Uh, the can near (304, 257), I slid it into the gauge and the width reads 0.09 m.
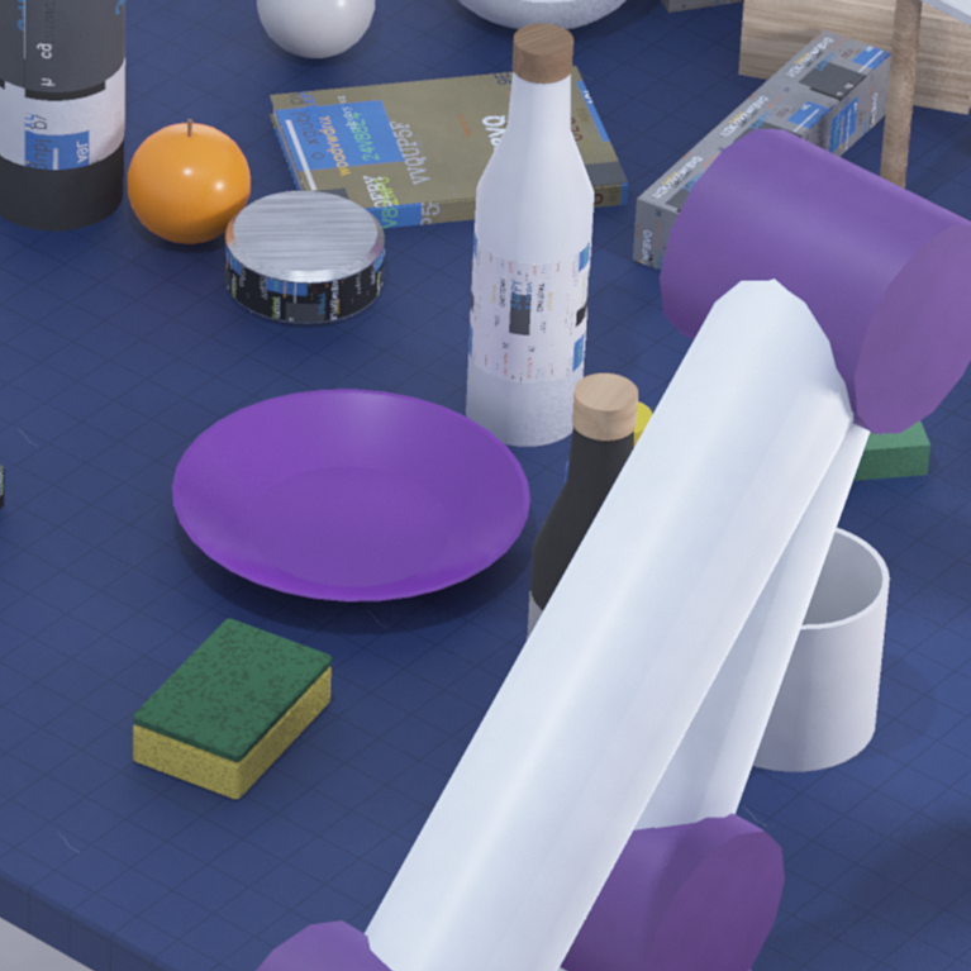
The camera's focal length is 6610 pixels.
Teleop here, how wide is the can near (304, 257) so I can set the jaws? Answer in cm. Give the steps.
Real size = 9.0 cm (as stated)
So the width is 9.0 cm.
